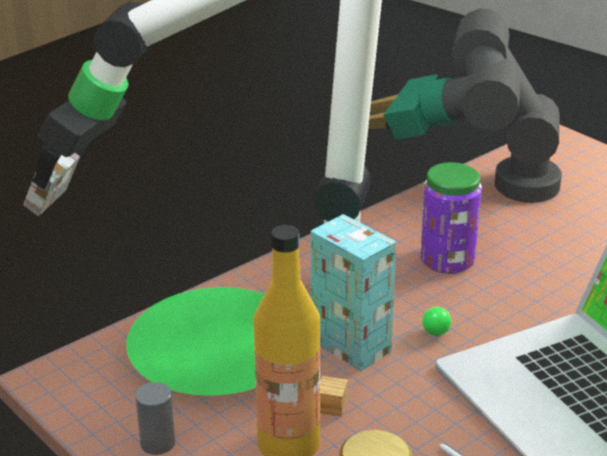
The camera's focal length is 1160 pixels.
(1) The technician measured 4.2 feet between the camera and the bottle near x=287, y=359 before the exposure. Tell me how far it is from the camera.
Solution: 4.2 feet
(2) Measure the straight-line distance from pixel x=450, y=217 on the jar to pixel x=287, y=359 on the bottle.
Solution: 1.5 feet
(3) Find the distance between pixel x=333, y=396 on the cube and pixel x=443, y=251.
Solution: 1.2 feet
